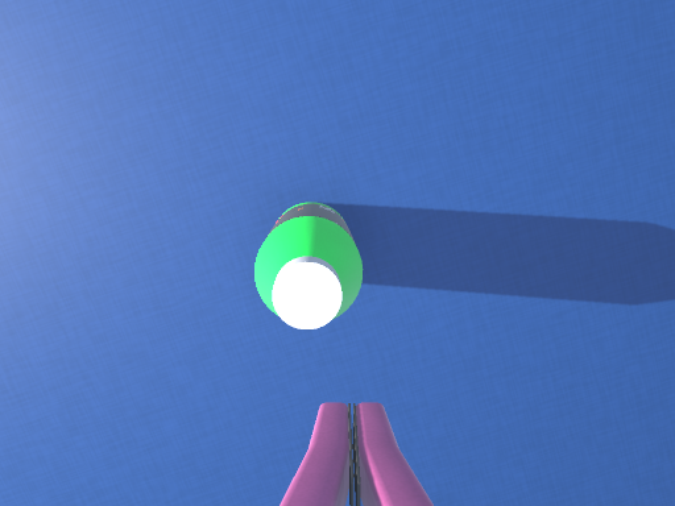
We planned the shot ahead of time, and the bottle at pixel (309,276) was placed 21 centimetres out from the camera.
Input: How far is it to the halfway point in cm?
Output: 10.5 centimetres
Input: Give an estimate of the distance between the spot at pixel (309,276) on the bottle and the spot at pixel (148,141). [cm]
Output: 18.4 centimetres
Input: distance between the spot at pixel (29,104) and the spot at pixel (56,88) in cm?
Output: 2 centimetres
